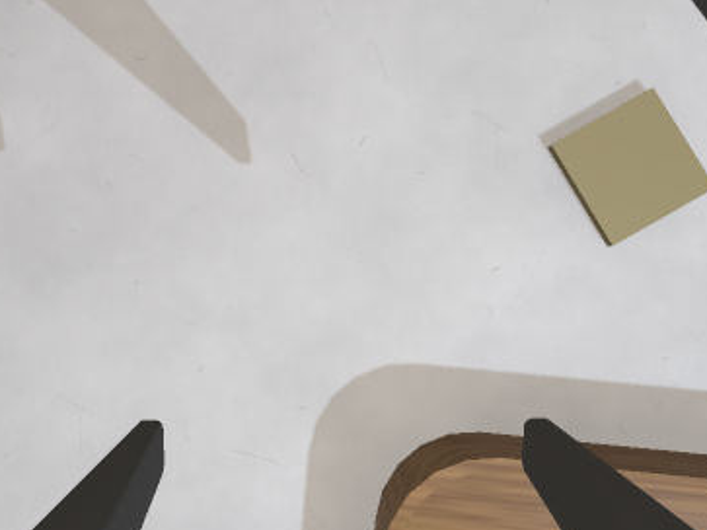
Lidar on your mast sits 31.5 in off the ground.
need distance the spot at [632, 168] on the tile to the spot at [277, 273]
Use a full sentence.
From the spot at [632, 168] on the tile to the spot at [277, 273] it is 5.7 in.
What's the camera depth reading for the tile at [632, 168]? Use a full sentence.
Measured from the camera, the tile at [632, 168] is 9 in away.
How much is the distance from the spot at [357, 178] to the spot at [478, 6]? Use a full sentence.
Between the spot at [357, 178] and the spot at [478, 6], the distance is 3.4 in.
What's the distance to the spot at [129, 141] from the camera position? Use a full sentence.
Seen from the camera, the spot at [129, 141] lies at a depth of 9 in.
